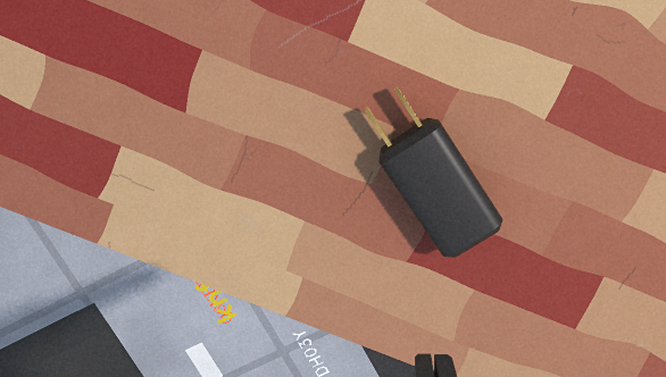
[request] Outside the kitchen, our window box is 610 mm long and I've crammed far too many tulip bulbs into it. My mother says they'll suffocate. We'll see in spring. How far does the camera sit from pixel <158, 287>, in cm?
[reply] 25.6
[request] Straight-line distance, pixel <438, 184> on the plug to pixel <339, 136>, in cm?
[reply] 4.1
